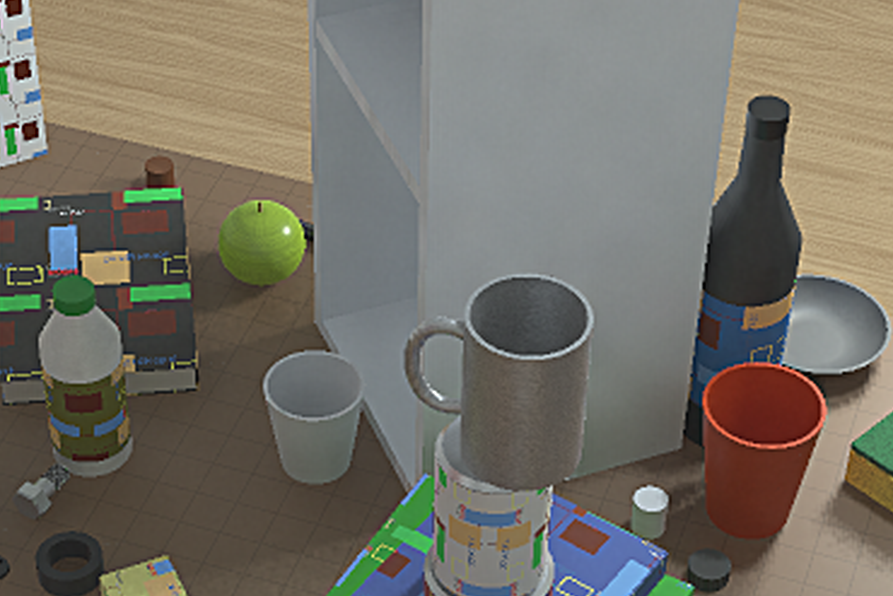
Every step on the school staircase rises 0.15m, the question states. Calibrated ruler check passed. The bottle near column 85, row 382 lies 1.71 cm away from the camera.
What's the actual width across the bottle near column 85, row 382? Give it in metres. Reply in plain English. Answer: 0.06m
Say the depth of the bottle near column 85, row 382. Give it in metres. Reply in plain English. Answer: Roughly 1.71m. The 1.71 cm figure must have the wrong number or unit.
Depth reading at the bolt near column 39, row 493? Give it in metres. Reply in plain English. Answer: Depth: 1.73m.
